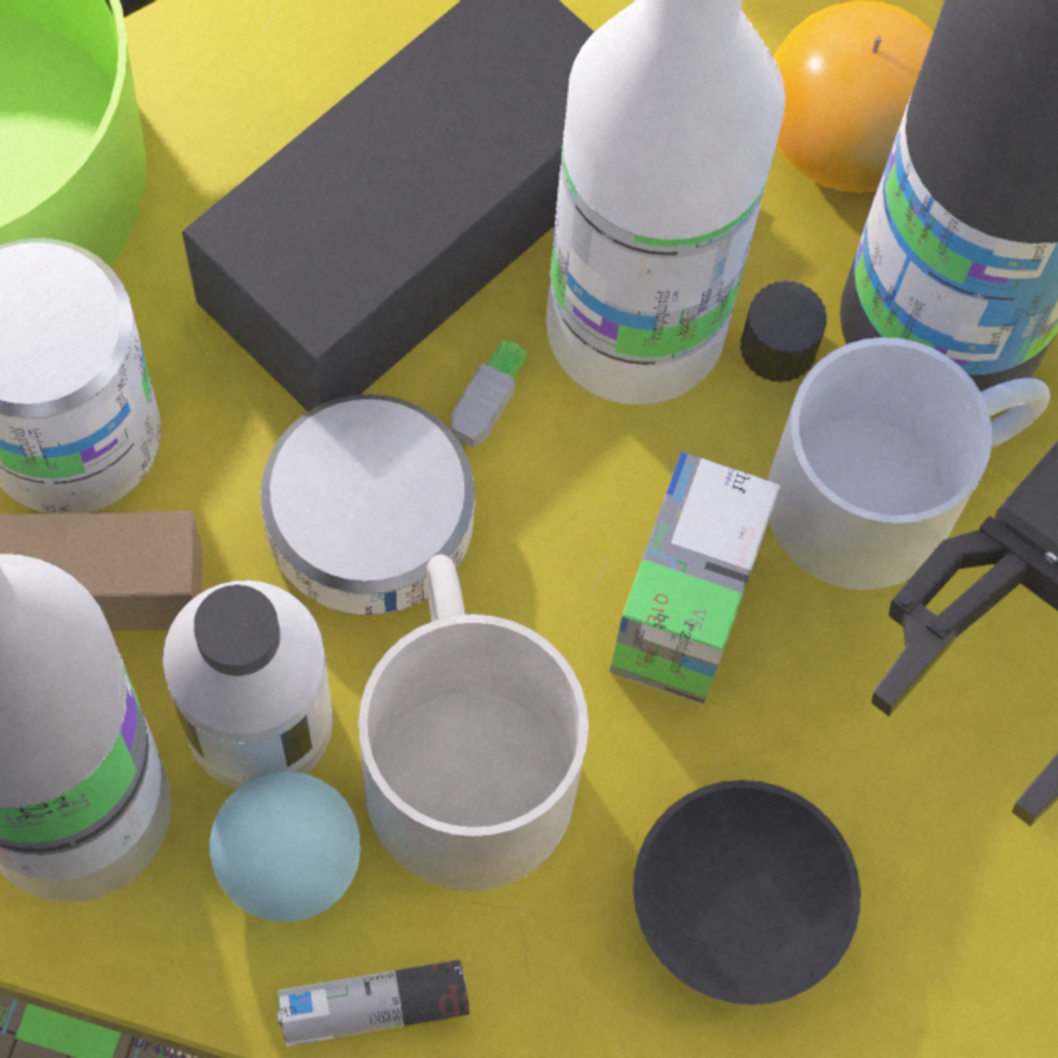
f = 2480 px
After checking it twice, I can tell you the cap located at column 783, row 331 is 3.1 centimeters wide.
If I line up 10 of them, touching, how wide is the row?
31 centimeters.
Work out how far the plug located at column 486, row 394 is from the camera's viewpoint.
101 centimeters.
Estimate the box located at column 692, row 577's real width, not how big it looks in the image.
3.9 centimeters.
